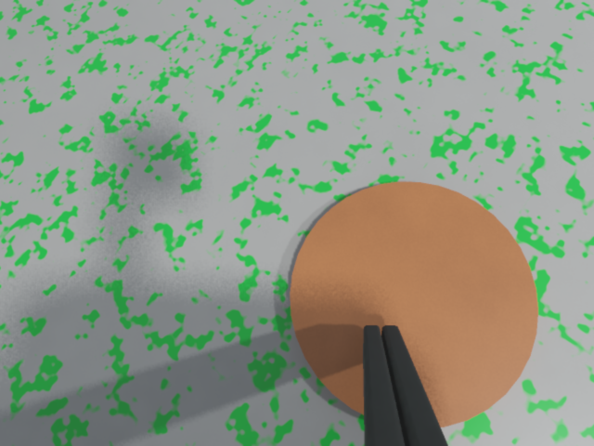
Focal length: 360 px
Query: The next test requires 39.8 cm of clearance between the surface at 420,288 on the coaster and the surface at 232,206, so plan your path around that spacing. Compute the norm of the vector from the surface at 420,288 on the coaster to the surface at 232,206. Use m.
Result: 0.093 meters.
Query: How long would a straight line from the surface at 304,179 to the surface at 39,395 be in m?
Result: 0.145 meters.
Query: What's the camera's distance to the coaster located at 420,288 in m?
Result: 0.139 meters.
